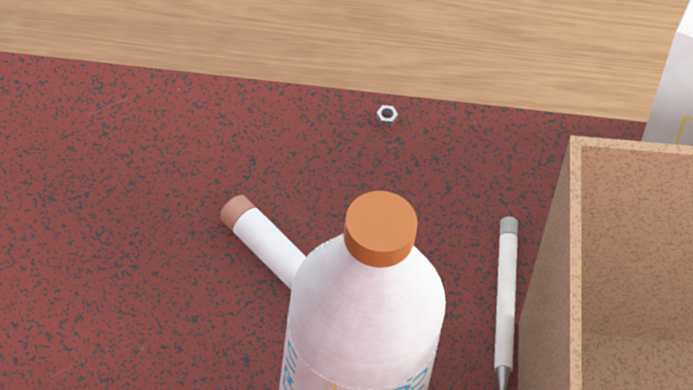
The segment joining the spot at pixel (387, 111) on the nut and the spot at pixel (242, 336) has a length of 15.7 cm.
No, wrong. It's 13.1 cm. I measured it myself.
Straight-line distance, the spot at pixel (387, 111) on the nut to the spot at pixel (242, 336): 13.1 cm.
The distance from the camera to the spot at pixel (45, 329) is 105.1 cm.
